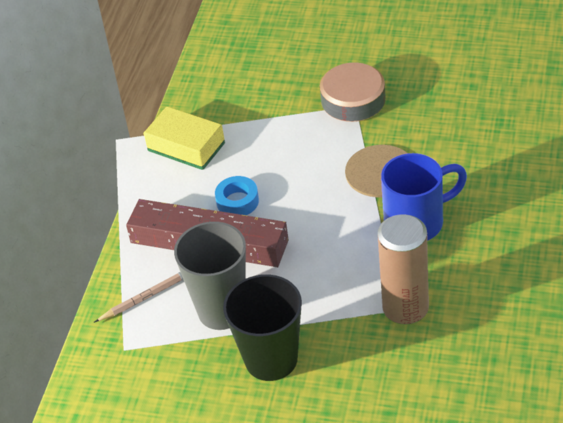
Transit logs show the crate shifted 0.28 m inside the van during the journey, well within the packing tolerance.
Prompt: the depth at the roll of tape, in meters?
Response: ~1.75 m.

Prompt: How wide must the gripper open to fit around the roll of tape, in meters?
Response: ~0.05 m.

